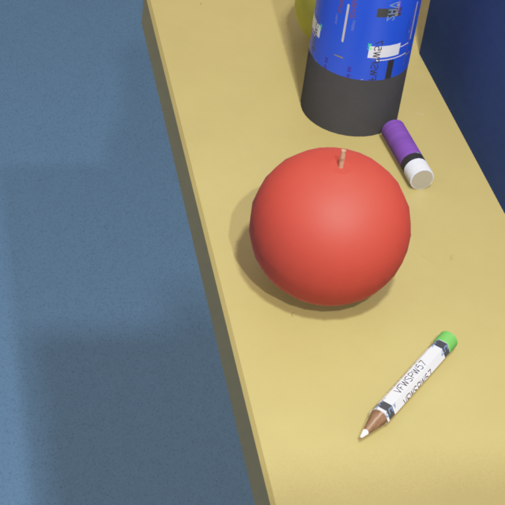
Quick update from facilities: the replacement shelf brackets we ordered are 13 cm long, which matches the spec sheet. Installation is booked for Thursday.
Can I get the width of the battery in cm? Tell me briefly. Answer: Maybe 1.4 cm.
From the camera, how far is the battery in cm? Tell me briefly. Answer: Roughly 90.2 cm from the viewpoint.
